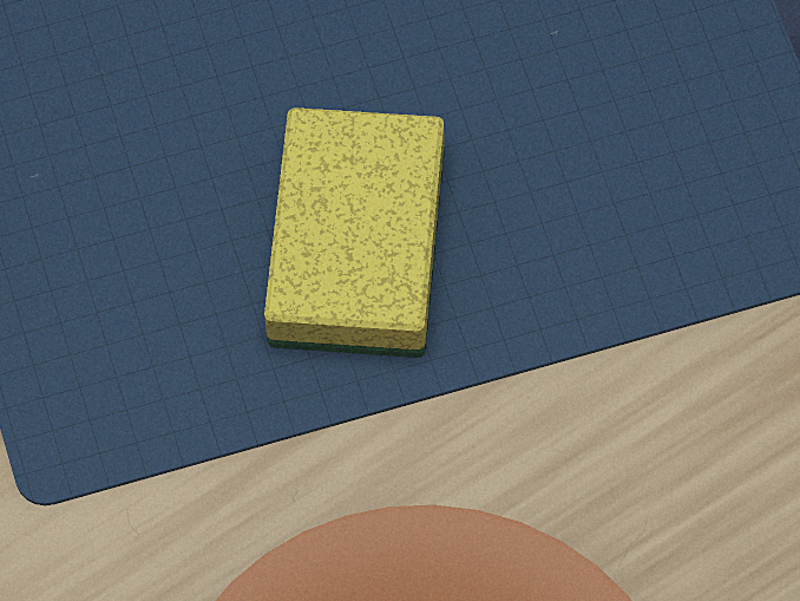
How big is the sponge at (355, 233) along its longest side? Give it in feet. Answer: Approximately 0.3 feet.
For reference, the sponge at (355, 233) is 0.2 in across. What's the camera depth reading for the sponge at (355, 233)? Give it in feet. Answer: Approximately 5.3 feet.
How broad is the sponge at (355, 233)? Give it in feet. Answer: 0.2 in can't be right. It looks like about 0.2 feet.
